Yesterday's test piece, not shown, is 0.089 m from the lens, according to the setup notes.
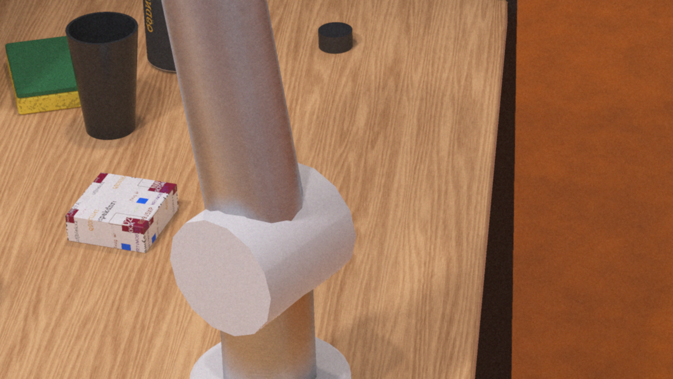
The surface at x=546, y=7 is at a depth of 4.19 m.
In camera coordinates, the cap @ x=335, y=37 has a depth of 2.36 m.
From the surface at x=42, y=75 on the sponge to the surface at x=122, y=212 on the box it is 0.29 m.
